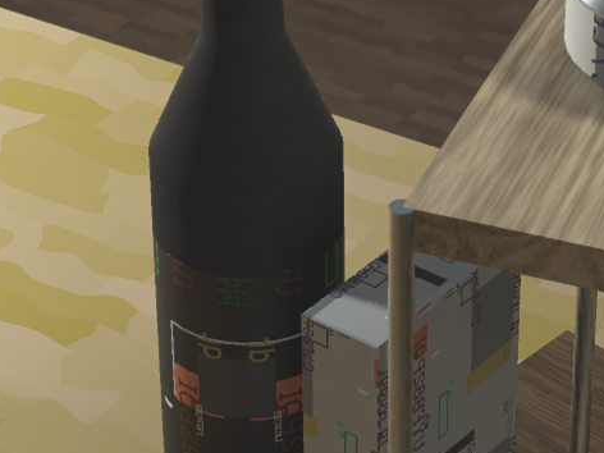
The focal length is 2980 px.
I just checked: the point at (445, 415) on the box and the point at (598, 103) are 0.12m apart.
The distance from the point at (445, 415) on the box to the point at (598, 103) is 0.12m.
